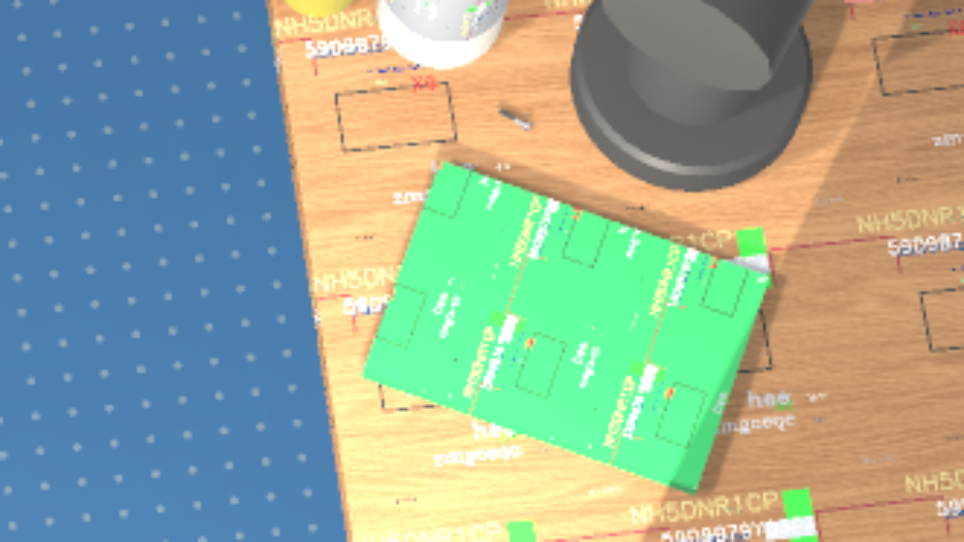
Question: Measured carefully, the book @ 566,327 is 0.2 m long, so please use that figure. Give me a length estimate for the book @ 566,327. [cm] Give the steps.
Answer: Actual size ≈ 20.0 cm (from the question)
So the length is 20.0 cm.
